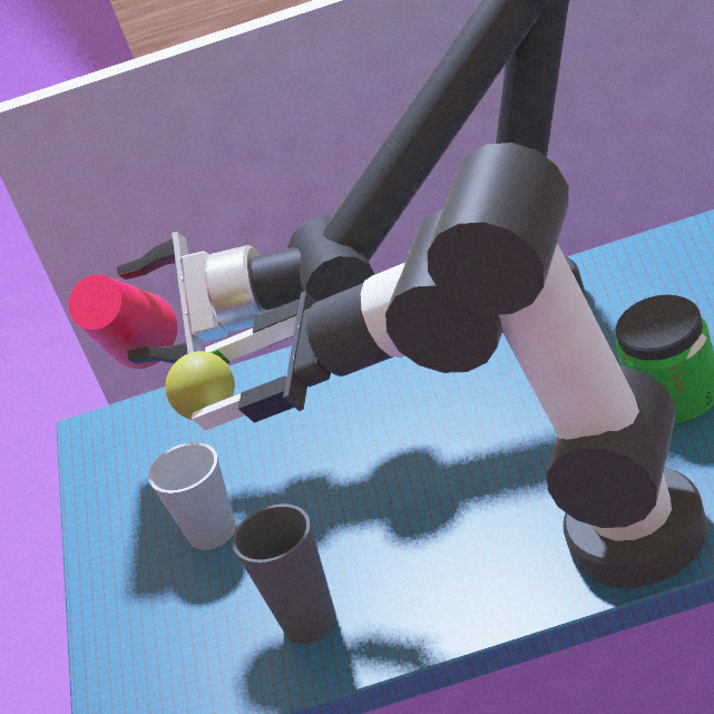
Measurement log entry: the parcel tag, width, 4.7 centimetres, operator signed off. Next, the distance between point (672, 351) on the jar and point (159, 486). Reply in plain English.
The distance is about 49 centimetres.
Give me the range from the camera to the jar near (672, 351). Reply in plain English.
Roughly 201 centimetres from the viewpoint.
